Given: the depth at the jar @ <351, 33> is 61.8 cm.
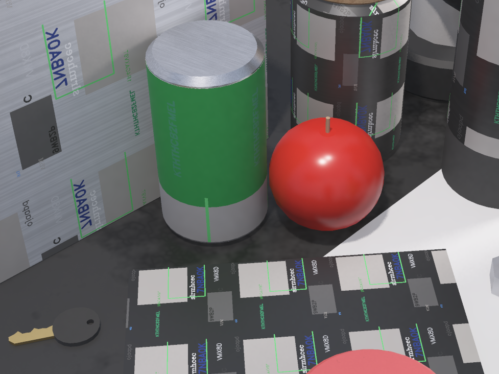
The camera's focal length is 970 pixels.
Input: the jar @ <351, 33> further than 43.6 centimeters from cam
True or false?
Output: true
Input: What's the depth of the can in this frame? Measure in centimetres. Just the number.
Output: 56.7
